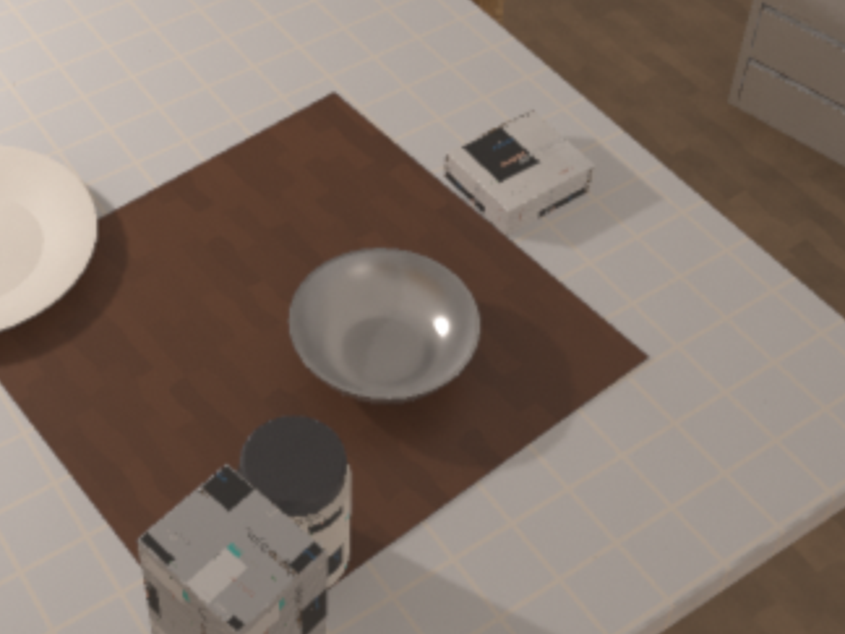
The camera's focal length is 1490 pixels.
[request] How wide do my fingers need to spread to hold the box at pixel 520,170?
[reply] ~9.1 centimetres
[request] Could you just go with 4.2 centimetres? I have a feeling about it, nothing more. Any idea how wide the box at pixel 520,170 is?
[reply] ~9.1 centimetres
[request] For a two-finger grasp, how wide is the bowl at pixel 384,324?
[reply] ~13 centimetres
